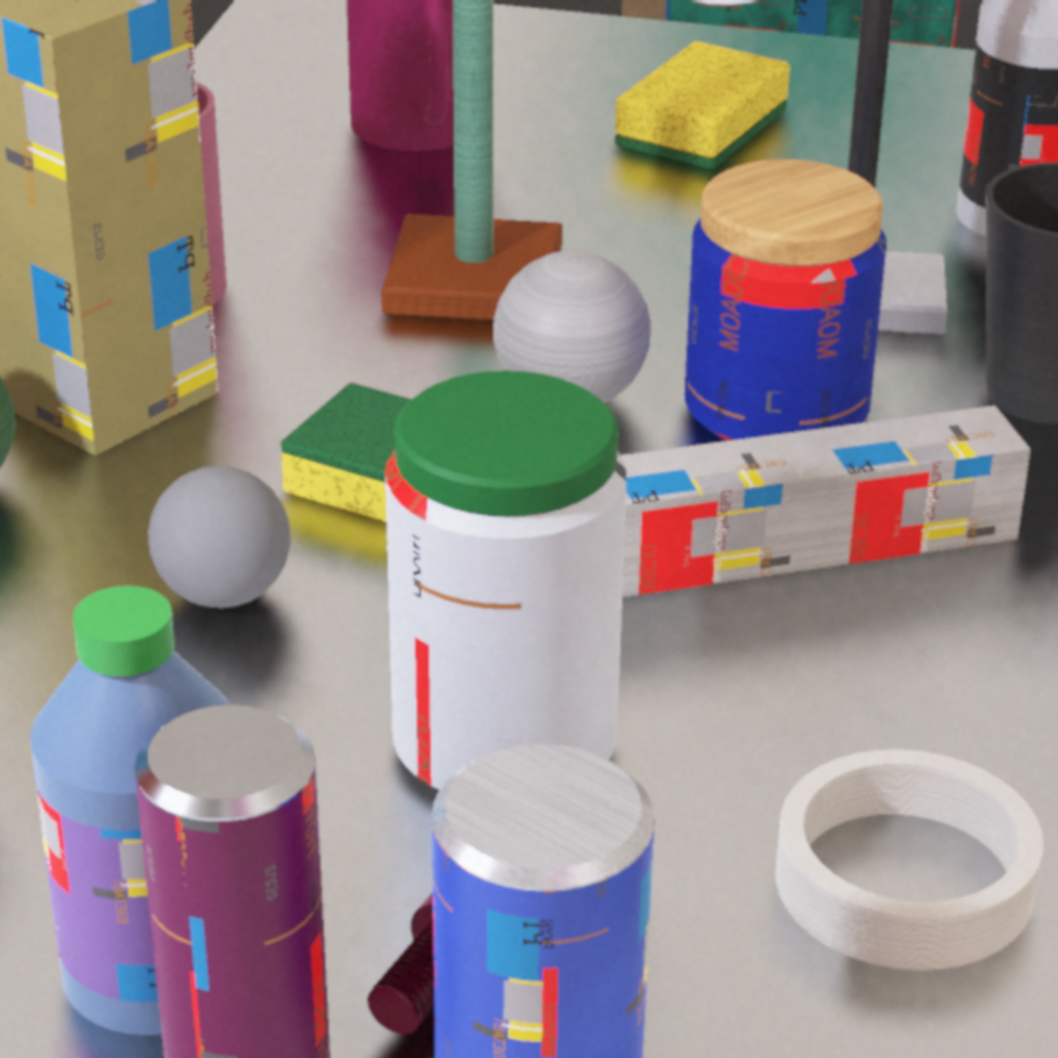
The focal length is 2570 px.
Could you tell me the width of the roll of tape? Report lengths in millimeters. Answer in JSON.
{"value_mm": 89}
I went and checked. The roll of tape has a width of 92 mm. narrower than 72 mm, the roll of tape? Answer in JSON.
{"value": false}
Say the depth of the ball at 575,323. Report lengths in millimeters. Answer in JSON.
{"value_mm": 1167}
